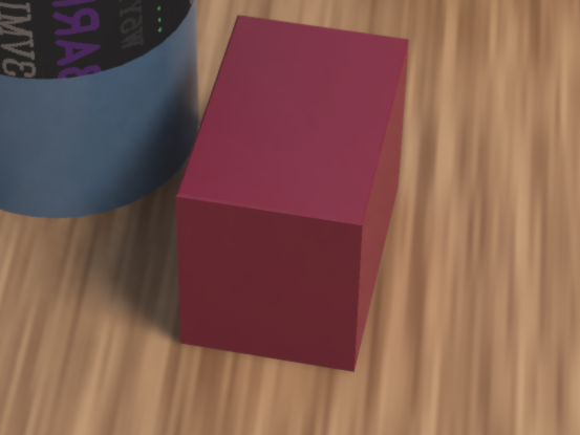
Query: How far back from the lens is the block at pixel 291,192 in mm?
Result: 402 millimeters
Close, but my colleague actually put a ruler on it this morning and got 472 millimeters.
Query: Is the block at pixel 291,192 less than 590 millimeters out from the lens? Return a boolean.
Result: True
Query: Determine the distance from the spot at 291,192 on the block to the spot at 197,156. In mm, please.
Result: 24 millimeters
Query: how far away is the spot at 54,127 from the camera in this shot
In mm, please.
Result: 513 millimeters
